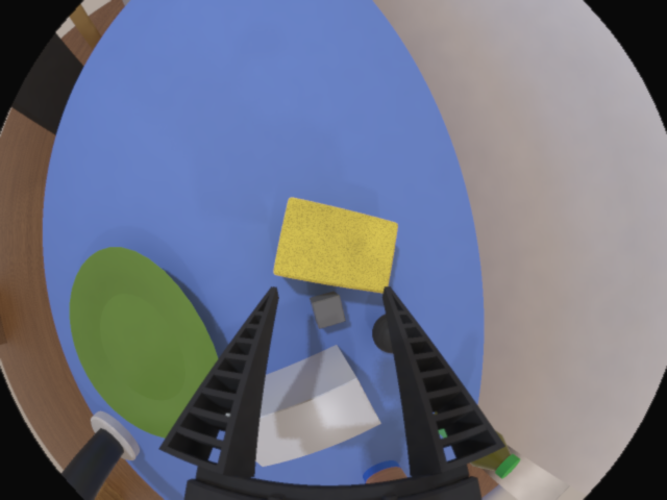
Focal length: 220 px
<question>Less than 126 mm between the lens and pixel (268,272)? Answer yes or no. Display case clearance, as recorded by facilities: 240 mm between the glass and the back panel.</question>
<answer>no</answer>
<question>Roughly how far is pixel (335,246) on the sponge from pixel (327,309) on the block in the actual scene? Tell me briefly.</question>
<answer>Close to 53 mm.</answer>
